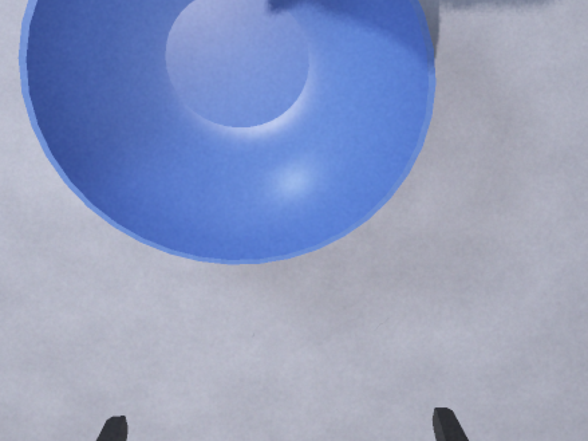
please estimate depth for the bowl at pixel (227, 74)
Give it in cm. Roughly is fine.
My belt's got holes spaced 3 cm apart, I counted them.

31 cm

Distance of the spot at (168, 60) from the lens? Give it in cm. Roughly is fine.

30 cm

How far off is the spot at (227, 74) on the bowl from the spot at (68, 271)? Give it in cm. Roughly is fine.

16 cm

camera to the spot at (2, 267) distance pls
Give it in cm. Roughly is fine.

38 cm

